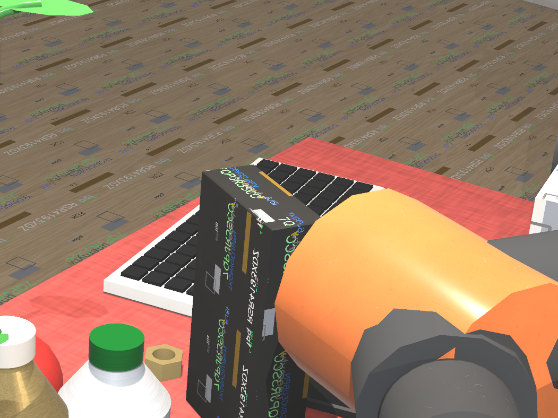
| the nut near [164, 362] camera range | 95.8 centimeters. |
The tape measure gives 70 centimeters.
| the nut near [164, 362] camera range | 70 centimeters. |
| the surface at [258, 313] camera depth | 60.5 centimeters. |
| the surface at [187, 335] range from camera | 74.7 centimeters. |
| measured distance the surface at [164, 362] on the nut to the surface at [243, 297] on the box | 10.2 centimeters. |
